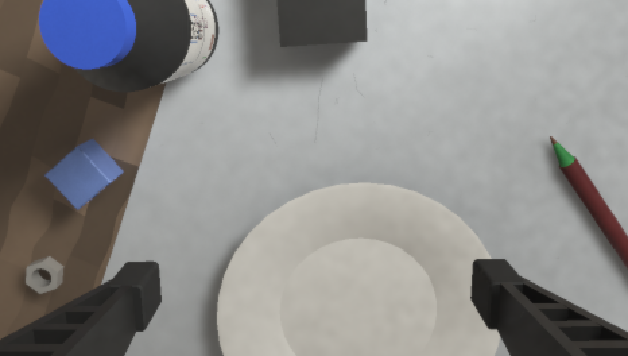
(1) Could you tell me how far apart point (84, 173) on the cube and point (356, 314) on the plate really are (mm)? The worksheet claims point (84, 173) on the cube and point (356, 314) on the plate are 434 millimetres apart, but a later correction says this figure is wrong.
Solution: That's roughly 188 millimetres.
